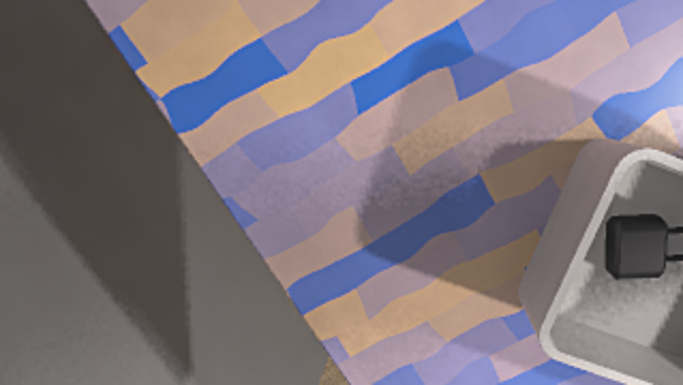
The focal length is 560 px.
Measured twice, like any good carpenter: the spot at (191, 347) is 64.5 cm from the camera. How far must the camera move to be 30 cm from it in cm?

That comes to 34.5 cm.

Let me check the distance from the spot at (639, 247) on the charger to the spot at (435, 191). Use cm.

It comes to 11.4 cm.

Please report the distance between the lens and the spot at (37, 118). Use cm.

That's 65.5 cm.

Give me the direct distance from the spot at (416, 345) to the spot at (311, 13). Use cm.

19.3 cm

